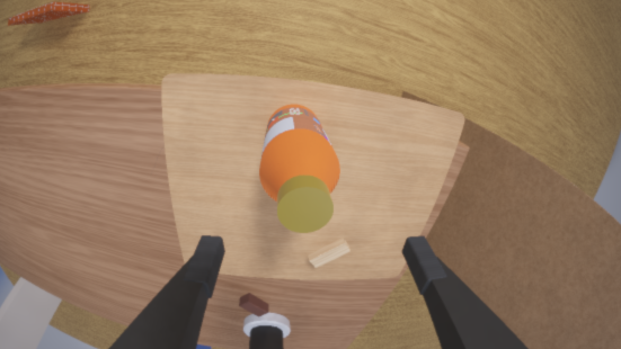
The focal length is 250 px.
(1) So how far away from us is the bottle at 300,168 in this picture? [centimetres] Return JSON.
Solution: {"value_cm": 14.1}
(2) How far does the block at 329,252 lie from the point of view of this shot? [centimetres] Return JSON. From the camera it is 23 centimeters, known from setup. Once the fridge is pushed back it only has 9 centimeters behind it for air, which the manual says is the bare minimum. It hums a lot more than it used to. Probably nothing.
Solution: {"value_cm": 23}
